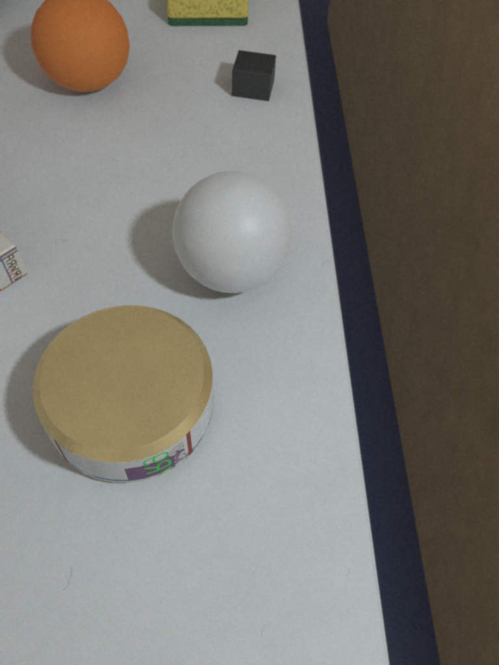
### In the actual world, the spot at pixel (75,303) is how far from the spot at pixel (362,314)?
approx 1064 mm

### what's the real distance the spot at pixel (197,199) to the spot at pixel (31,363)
Approximately 125 mm.

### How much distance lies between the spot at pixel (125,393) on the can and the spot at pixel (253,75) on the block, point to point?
I'd say 270 mm.

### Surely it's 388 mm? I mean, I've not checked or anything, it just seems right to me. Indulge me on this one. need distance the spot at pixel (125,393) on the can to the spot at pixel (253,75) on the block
I'd say 270 mm.

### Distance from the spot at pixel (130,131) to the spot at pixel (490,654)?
It's about 779 mm.

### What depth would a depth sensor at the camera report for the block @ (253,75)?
I'd say 448 mm.

